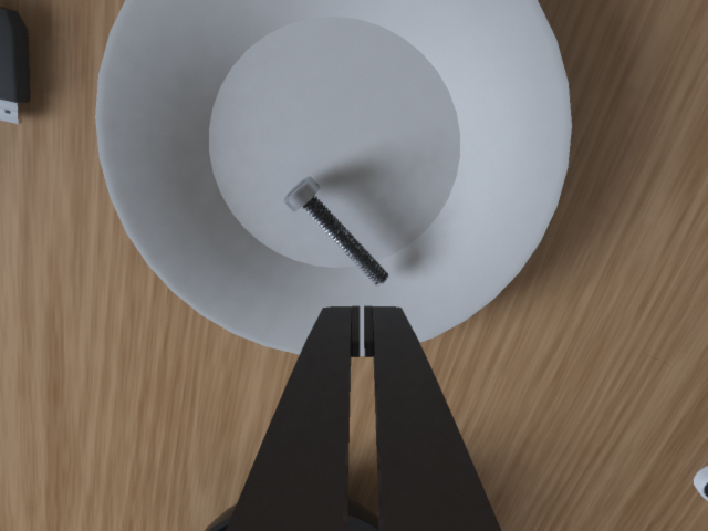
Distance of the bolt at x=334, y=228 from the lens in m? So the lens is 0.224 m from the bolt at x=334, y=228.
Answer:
0.224 m
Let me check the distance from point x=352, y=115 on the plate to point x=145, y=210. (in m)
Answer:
0.093 m
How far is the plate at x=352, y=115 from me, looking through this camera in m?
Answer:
0.218 m
